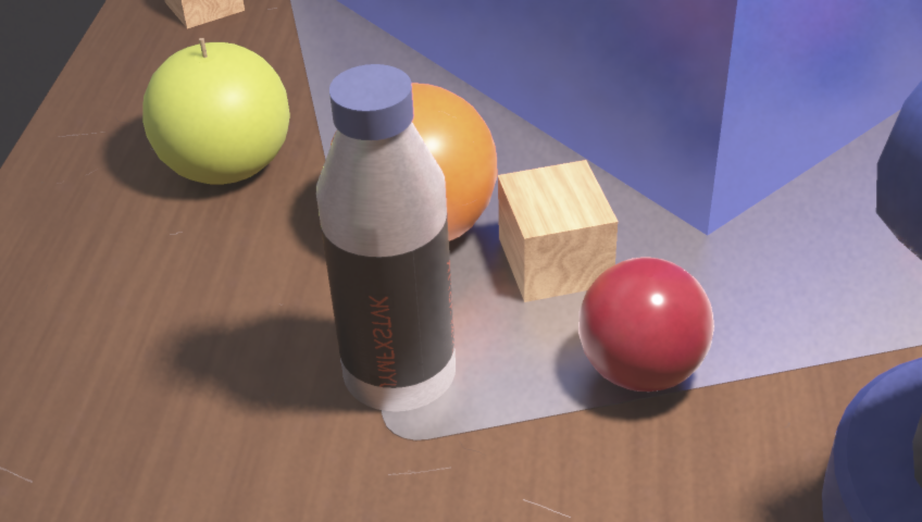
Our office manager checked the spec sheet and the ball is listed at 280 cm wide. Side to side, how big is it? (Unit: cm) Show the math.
280 cm can't be right, so I'll go by the picture.
Distance ≈ 50.6 cm
Opposite edges: (578, 324), (713, 324)
Apparent size = 713 - 578 = 135 px
Focal length ≈ 1220 px
Physical size = distance × apparent size / focal length = 50.6 × 135 / 1220 = 5.6 cm
